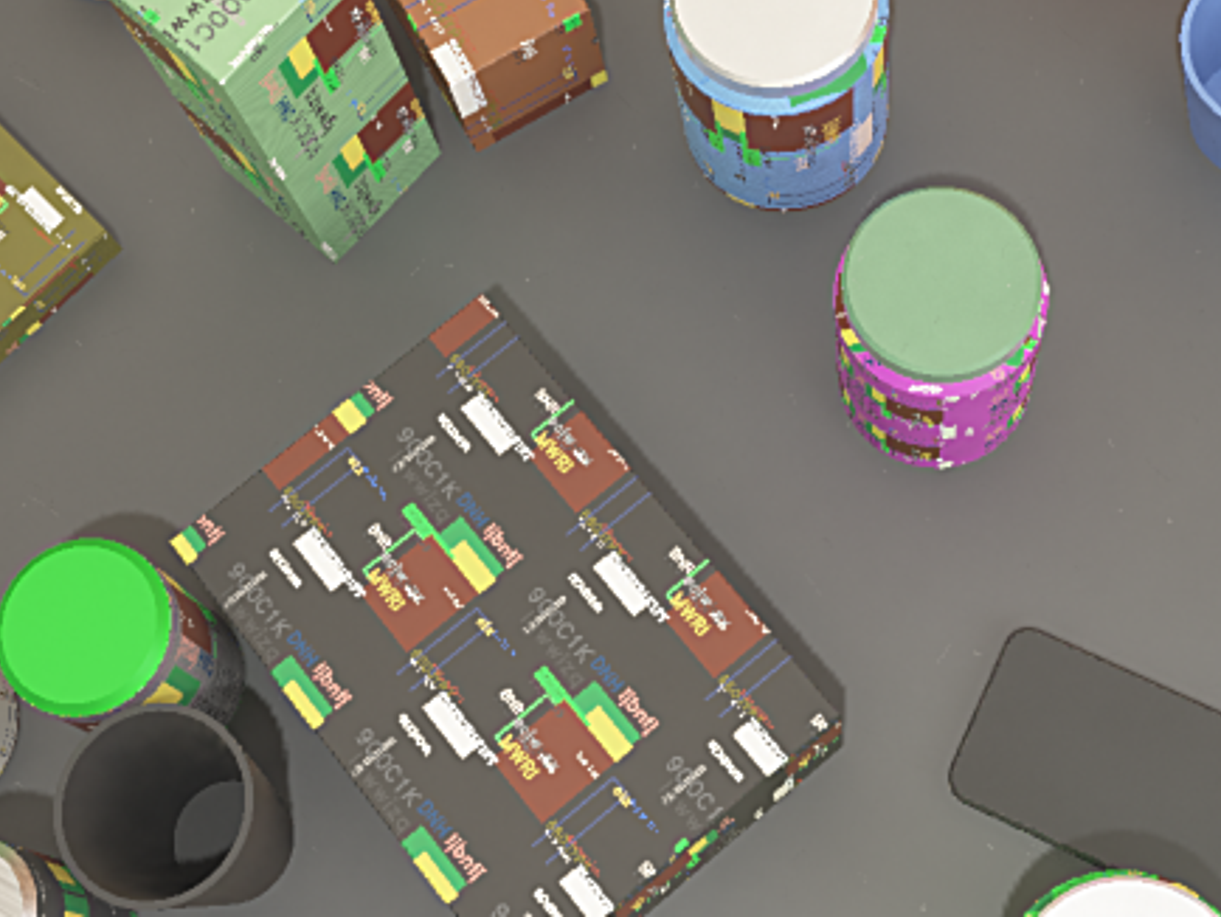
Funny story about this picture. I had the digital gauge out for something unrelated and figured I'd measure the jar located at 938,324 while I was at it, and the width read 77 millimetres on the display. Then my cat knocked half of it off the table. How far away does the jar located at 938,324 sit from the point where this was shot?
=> 904 millimetres
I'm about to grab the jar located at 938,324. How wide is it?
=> 77 millimetres
